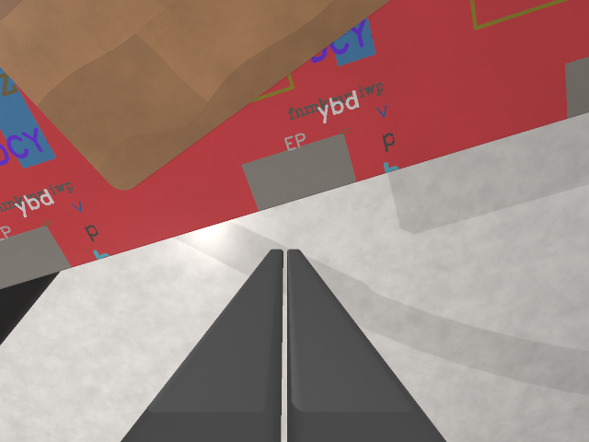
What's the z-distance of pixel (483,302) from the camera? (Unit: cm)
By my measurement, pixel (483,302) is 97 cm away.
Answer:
97 cm
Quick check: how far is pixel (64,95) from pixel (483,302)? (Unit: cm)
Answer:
About 91 cm
